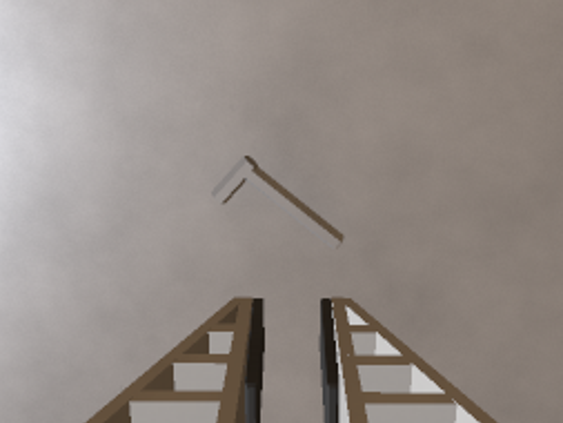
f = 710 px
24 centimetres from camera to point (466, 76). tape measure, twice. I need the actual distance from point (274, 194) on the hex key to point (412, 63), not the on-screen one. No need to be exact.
7 centimetres
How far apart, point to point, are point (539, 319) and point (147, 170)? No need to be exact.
16 centimetres
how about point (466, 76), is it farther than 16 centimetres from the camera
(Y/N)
Y
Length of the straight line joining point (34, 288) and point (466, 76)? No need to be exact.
18 centimetres
